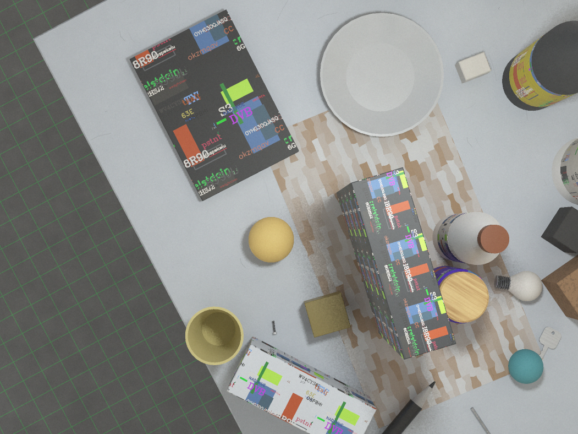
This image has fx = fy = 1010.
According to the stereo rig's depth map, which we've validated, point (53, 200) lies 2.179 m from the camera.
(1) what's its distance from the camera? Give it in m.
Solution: 2.179 m
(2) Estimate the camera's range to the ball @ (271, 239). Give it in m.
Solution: roughly 1.223 m
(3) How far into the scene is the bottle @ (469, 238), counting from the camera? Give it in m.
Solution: roughly 1.104 m
